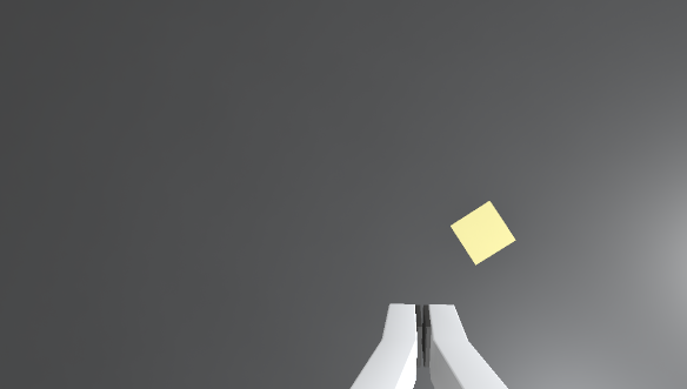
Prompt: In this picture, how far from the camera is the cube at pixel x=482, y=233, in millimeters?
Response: 250 mm.

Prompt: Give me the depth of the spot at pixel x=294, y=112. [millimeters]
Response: 317 mm.

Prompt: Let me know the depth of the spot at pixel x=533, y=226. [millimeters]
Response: 266 mm.

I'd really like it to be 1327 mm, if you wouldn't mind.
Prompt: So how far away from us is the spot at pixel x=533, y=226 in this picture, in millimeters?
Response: 266 mm.

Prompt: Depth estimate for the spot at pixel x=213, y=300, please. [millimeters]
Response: 325 mm.

